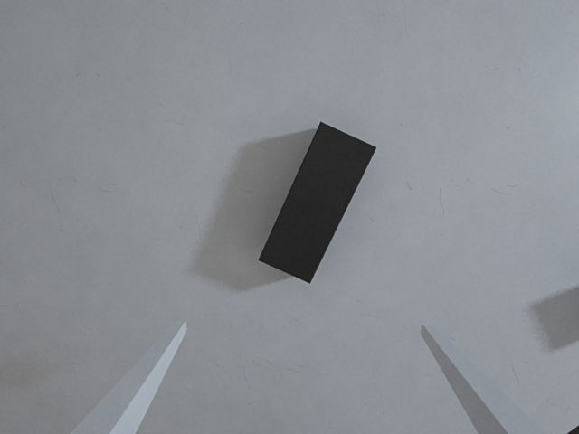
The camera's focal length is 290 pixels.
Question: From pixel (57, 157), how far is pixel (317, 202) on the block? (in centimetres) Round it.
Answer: 21 centimeters

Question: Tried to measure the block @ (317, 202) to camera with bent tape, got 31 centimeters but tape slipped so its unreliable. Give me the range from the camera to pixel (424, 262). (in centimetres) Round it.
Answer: 22 centimeters

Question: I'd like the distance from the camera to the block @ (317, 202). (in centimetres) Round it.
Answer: 19 centimeters

